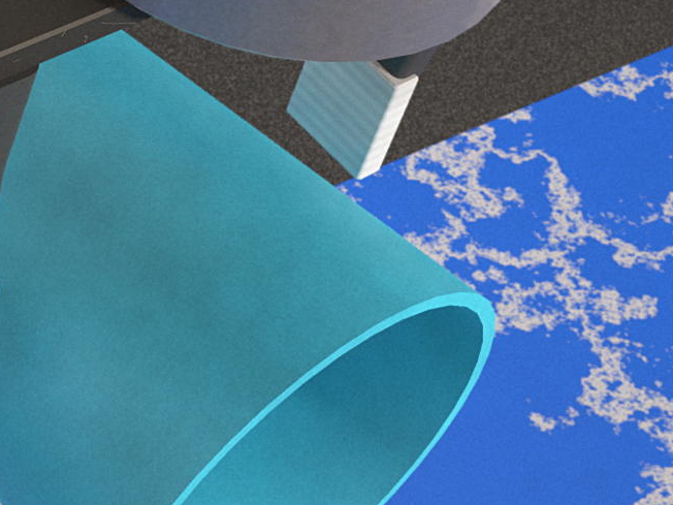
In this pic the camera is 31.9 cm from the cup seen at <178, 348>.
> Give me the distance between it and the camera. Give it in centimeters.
31.9 cm
